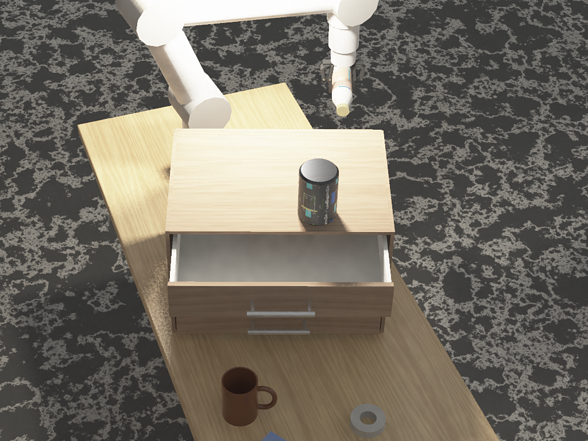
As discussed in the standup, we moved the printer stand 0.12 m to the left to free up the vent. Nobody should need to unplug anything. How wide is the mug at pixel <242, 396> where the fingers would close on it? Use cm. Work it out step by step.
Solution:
Depth ≈ 226.4 cm
Edge pixels: (222, 415), (258, 380)
Size in the image = √((258 - 222)² + (415 - 380)²) = 50 px
Focal length ≈ 1210 px
Physical size = depth · size in the image / focal length = 226.4 · 50 / 1210 = 9.4 cm
